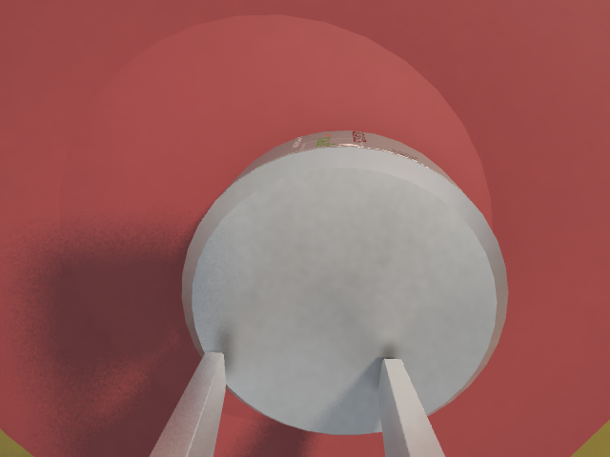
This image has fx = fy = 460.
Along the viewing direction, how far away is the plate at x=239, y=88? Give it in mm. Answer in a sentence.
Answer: The depth at the plate at x=239, y=88 is 133 mm.
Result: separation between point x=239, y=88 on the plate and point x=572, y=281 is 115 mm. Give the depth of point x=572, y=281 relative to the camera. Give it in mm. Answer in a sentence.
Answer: The depth at point x=572, y=281 is 139 mm.
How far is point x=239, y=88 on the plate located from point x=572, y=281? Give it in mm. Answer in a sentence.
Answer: The segment joining point x=239, y=88 on the plate and point x=572, y=281 has a length of 115 mm.
